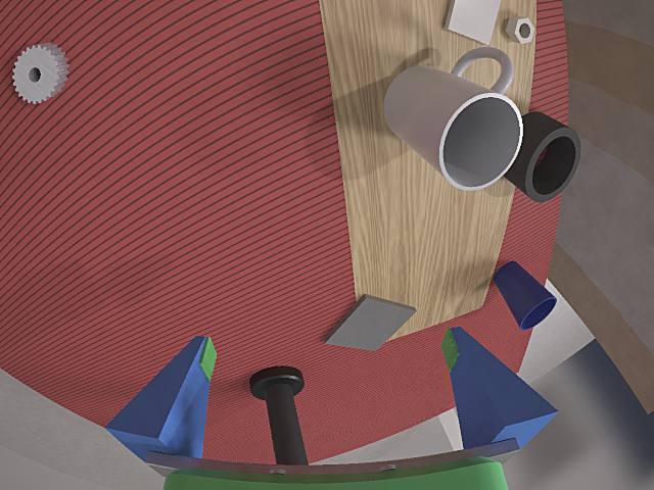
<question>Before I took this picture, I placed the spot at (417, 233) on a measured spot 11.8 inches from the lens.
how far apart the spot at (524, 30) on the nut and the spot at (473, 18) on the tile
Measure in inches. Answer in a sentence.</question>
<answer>The vector from the spot at (524, 30) on the nut to the spot at (473, 18) on the tile has a length of 2.1 inches.</answer>
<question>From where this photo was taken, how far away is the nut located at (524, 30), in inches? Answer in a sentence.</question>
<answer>The distance from the camera to the nut located at (524, 30) is 7.4 inches.</answer>
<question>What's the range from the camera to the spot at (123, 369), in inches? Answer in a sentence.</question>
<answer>The z-distance from the camera to the spot at (123, 369) is 12.8 inches.</answer>
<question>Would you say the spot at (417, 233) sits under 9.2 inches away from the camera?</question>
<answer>No</answer>
